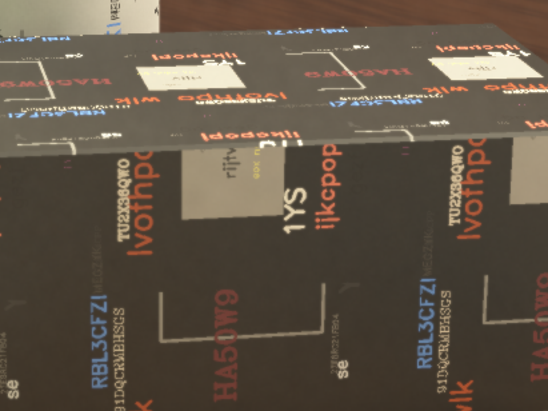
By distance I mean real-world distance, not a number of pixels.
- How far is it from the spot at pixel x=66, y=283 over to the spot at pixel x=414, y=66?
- 10.2 centimetres
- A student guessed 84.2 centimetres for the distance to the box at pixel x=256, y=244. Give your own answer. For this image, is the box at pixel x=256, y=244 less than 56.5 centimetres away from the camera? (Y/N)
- Y
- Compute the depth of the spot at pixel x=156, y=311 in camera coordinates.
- 39.7 centimetres
